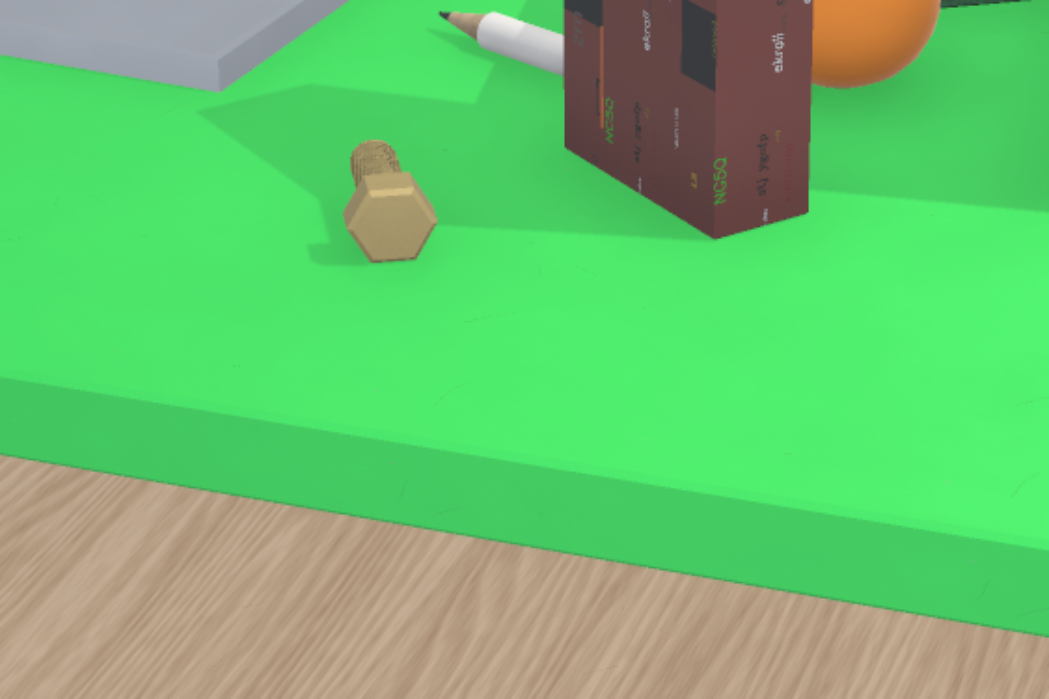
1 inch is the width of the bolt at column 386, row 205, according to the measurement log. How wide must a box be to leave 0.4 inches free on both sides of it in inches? 1.8
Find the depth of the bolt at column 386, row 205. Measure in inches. 42.4
